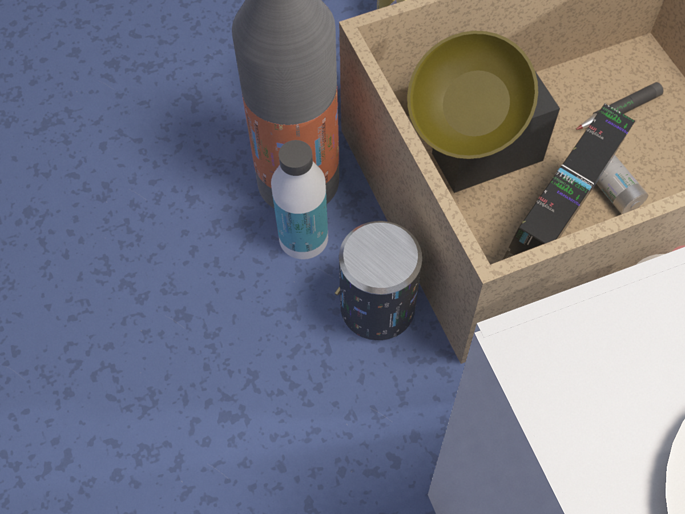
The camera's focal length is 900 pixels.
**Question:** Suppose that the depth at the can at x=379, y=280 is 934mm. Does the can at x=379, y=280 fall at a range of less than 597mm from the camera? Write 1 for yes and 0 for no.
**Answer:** 0

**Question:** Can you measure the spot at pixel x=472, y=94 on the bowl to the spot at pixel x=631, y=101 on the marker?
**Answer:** 263mm.

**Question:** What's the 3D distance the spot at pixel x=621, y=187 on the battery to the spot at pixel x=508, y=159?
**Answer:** 139mm.

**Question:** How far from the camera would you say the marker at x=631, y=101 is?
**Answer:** 1177mm.

